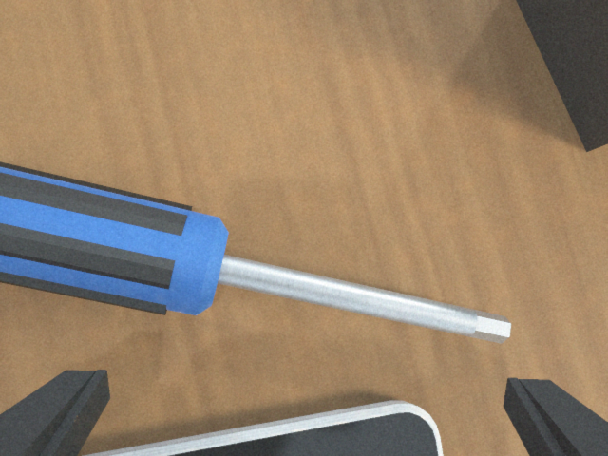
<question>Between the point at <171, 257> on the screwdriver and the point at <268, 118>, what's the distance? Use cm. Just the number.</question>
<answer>5.5</answer>
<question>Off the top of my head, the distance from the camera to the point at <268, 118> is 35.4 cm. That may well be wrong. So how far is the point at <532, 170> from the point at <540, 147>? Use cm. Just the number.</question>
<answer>0.8</answer>
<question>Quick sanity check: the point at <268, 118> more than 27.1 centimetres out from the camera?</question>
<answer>No.</answer>
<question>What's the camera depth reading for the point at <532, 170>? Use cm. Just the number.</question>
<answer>16.4</answer>
